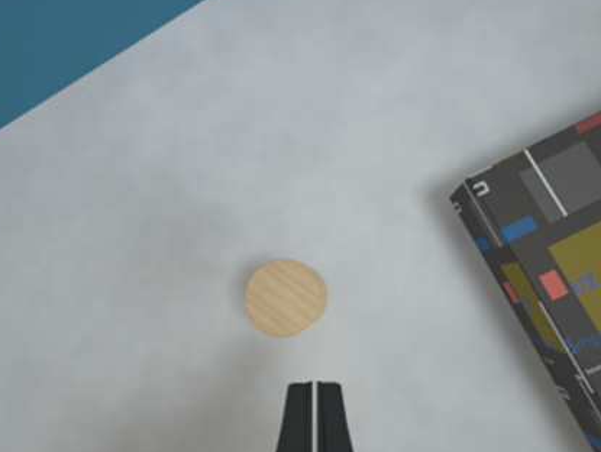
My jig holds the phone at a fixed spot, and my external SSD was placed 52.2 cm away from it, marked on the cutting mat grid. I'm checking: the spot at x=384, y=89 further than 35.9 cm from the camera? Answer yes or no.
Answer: no
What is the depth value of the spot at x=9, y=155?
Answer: 27.4 cm
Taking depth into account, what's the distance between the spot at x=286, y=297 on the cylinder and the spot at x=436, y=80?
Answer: 16.3 cm
